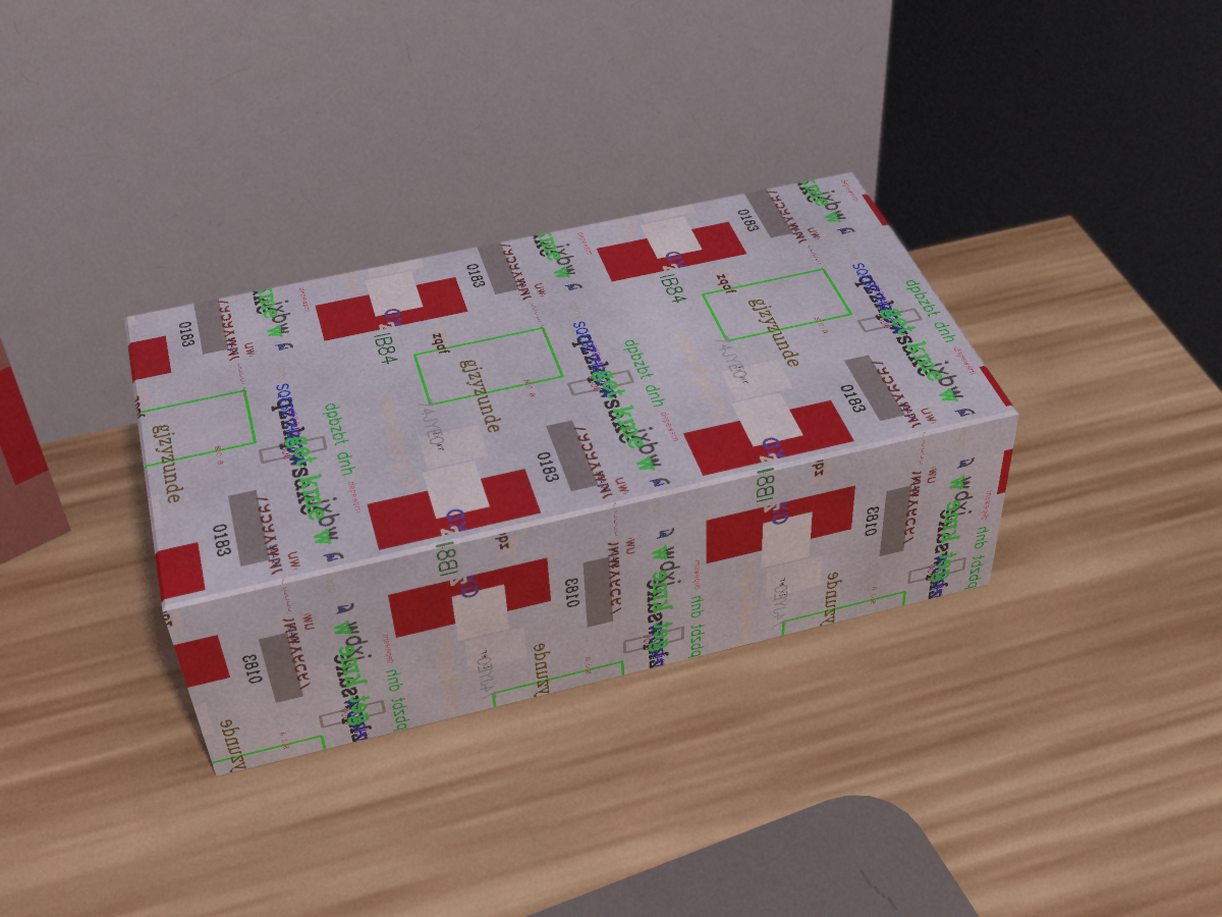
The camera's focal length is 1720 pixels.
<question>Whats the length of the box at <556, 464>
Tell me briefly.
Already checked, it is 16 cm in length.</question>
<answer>16 cm.</answer>
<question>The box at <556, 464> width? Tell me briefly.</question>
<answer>9.6 cm wide.</answer>
